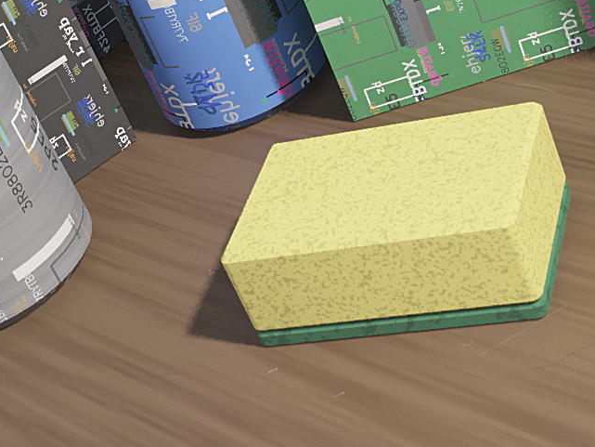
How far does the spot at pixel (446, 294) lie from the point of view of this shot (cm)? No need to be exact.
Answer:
47 cm
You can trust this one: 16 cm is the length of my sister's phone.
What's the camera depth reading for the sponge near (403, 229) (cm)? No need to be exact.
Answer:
46 cm
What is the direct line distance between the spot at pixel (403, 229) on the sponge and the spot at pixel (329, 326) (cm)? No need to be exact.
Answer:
5 cm
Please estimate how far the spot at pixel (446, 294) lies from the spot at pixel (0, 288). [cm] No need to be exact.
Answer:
18 cm
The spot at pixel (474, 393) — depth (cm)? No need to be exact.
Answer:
45 cm
